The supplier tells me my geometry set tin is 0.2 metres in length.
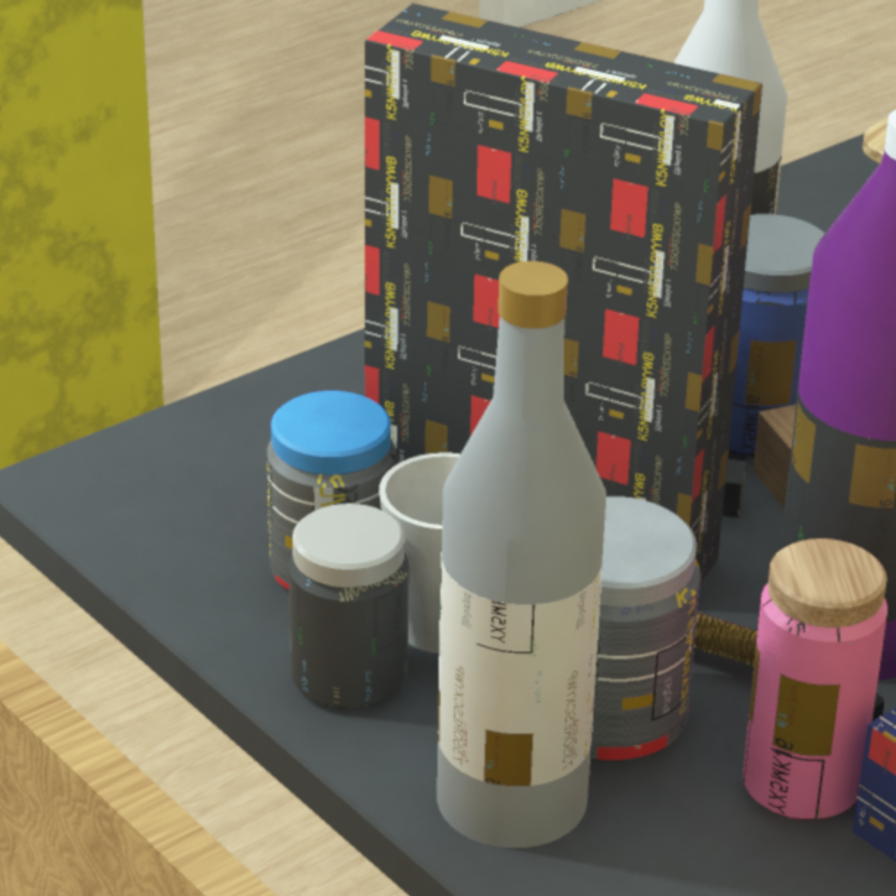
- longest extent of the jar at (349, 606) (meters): 0.11
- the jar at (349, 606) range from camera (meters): 1.35
